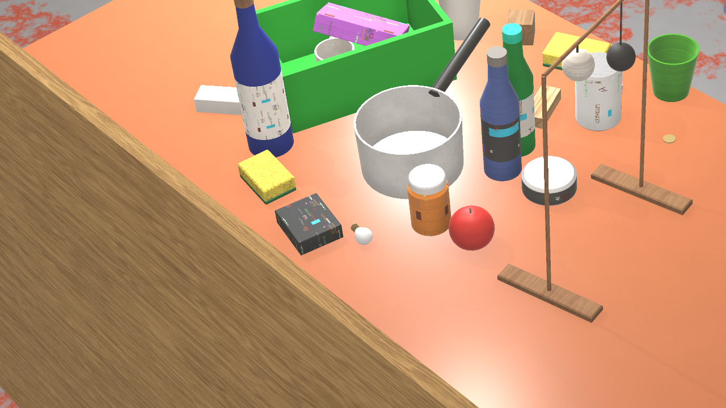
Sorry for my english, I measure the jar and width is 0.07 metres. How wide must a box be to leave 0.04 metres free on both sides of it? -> 0.15 metres.
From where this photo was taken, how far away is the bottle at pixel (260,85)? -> 2.69 metres.
